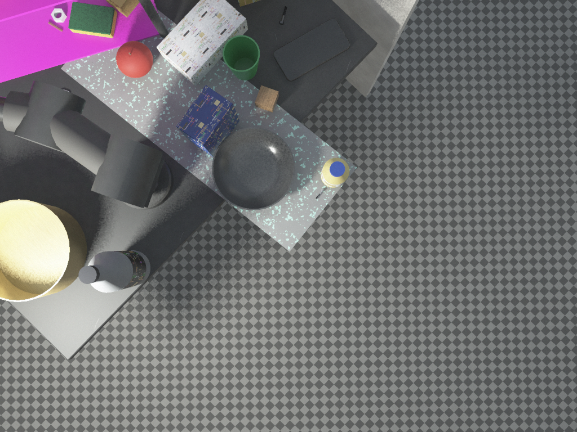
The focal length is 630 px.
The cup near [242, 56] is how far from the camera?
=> About 4.4ft
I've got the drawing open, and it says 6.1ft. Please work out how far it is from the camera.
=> 6.1ft
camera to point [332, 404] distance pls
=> About 9.1ft
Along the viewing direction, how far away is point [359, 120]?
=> About 9.3ft
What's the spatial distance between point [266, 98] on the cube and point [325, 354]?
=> About 4.6ft
